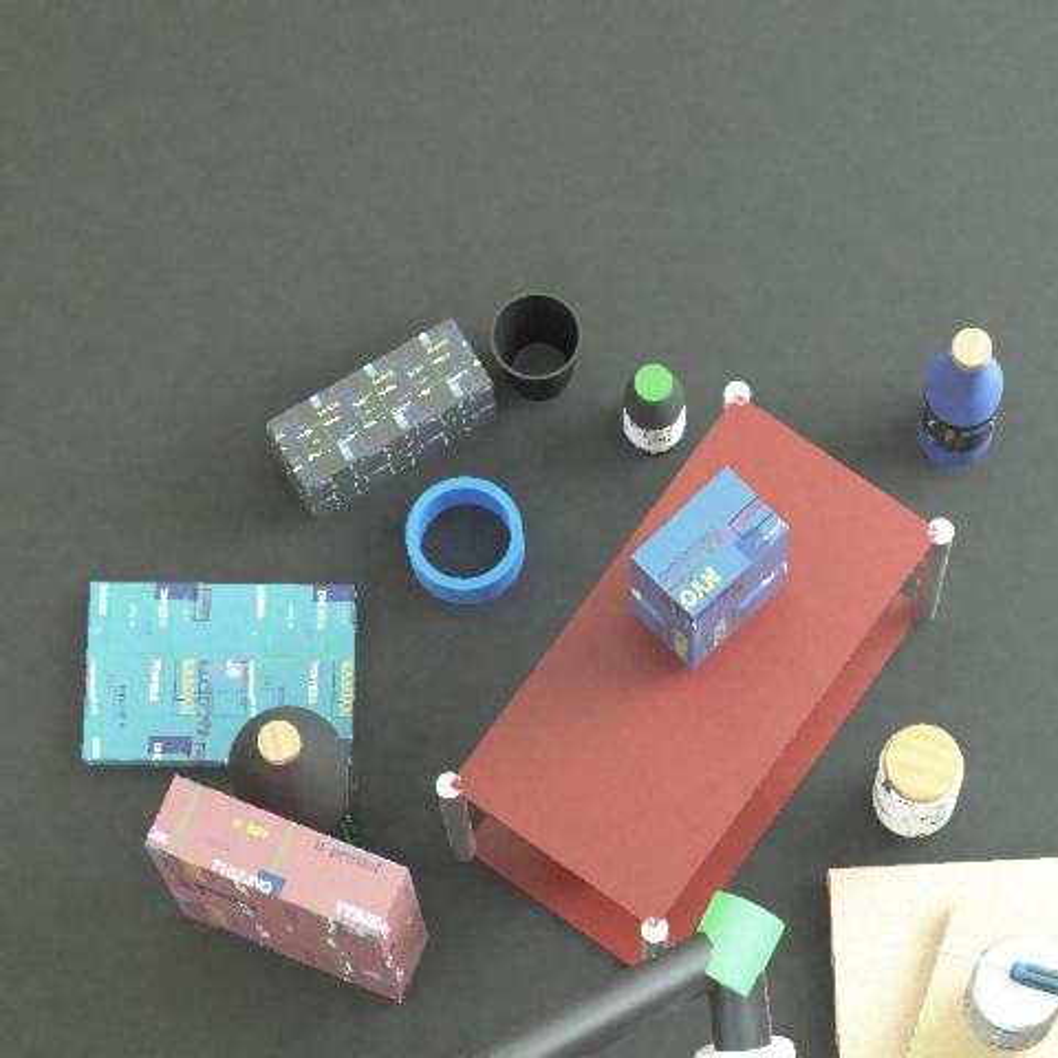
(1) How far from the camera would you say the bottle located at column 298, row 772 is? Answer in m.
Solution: 3.38
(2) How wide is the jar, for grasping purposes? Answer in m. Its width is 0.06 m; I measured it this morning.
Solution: 0.06
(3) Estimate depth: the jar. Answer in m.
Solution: 3.38
